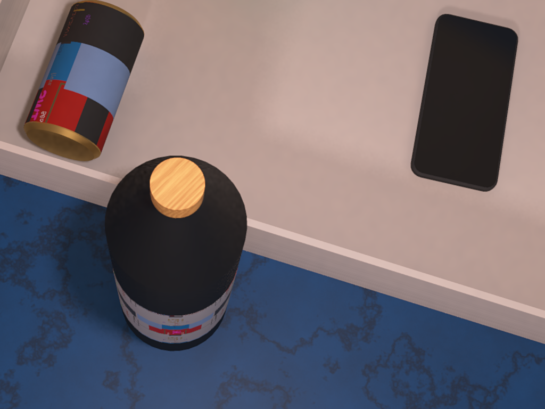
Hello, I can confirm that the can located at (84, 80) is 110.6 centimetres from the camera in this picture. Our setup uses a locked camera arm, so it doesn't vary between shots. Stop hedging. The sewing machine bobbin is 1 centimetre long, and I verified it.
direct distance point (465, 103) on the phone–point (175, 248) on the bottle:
54.5 centimetres
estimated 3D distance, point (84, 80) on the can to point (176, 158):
38.7 centimetres
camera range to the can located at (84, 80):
110.6 centimetres
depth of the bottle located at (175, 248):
79.5 centimetres
